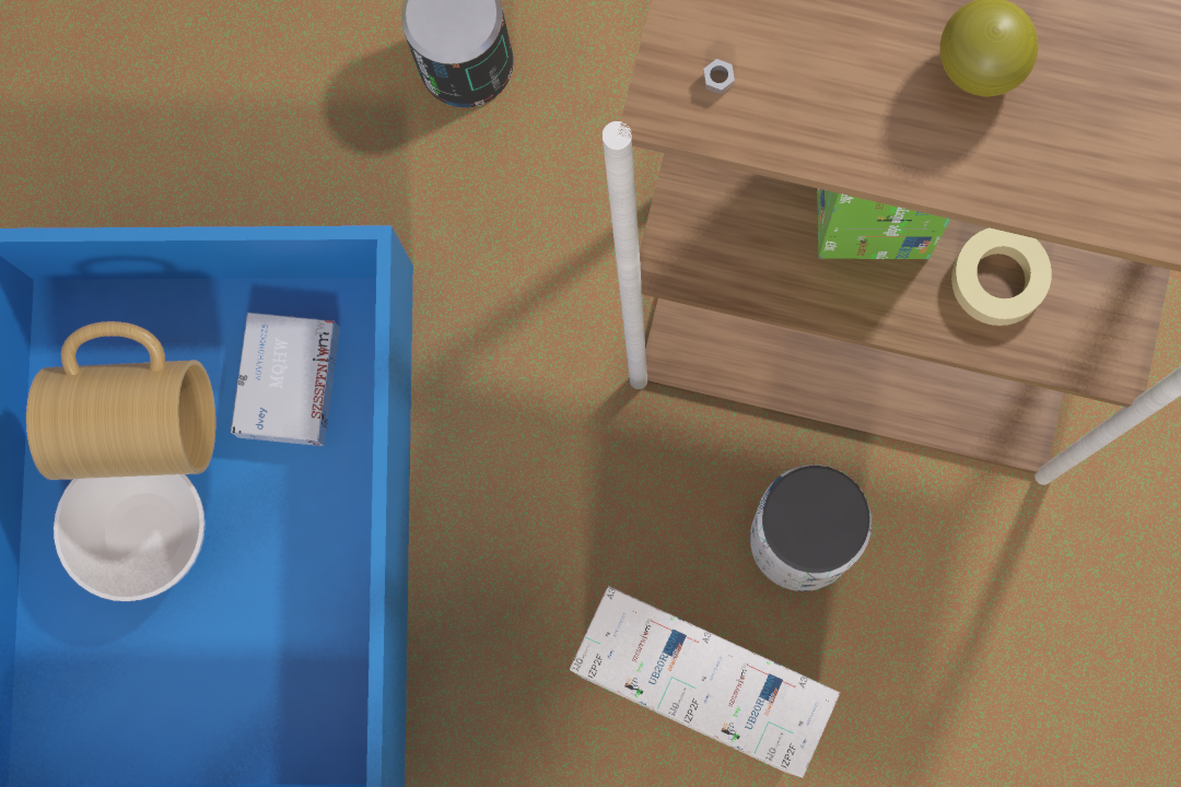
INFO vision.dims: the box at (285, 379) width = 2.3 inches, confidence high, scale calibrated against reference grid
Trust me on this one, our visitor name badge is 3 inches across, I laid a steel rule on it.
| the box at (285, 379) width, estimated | 2.3 inches |
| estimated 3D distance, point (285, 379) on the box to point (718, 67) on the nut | 22.2 inches |
